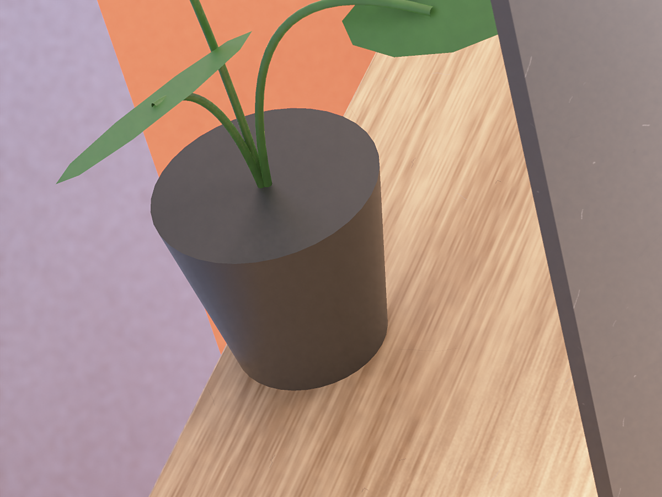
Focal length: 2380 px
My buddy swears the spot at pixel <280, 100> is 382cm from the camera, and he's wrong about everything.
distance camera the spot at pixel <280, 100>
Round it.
257cm.
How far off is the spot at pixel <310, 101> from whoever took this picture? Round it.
255cm.
